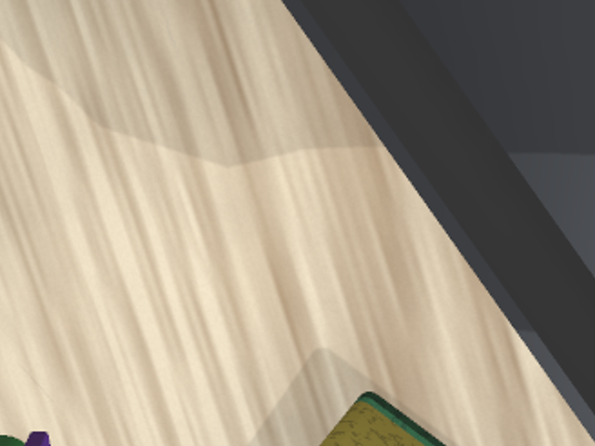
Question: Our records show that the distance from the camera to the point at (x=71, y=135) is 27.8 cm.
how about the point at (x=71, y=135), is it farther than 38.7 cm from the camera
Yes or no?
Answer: No.

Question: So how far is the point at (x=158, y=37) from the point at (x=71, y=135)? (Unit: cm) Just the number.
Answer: 3.2

